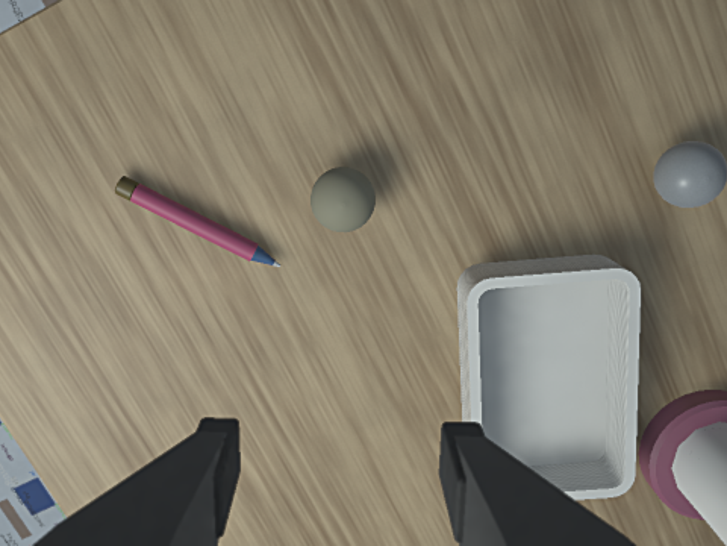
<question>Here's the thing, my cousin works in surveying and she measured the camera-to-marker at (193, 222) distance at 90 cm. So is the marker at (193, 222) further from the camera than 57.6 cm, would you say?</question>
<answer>yes</answer>
